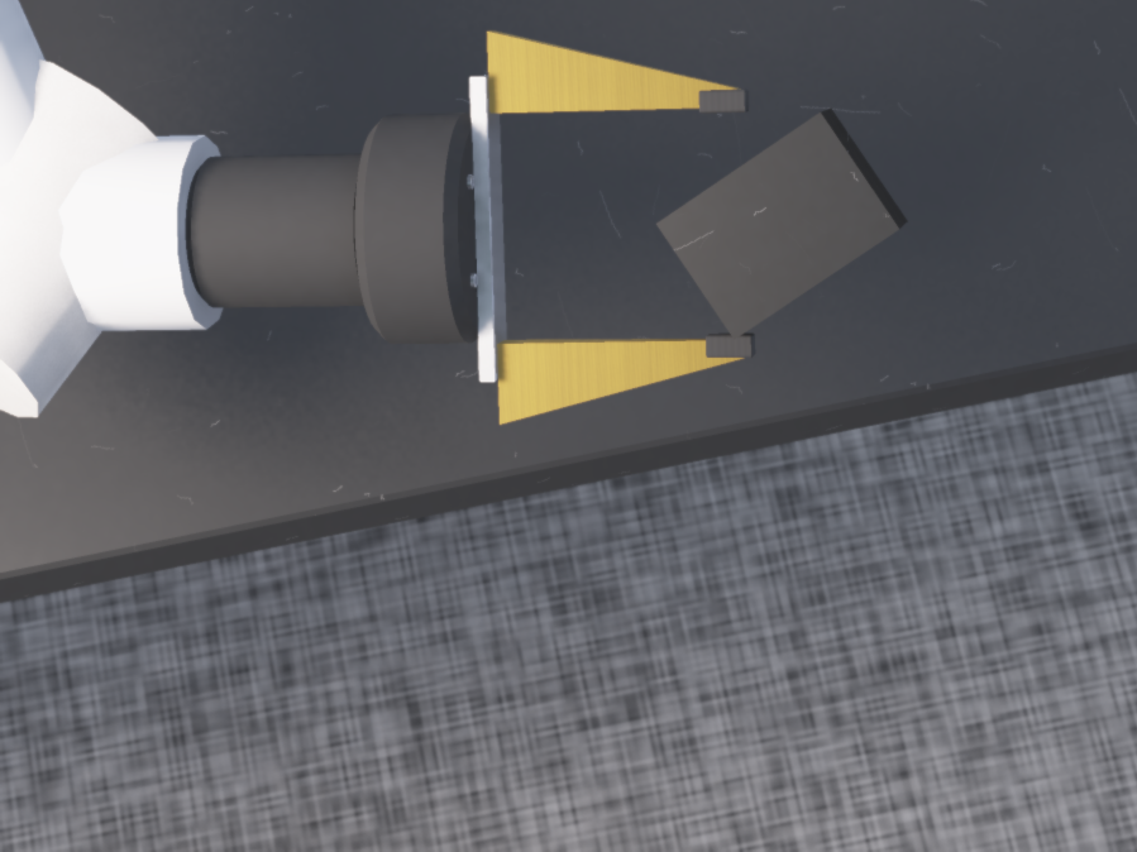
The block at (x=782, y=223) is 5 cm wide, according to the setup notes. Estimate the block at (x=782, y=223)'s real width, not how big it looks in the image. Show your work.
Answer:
True size = 5.0 cm (your figure)
No estimate is needed, so the answer is 5.0 cm.
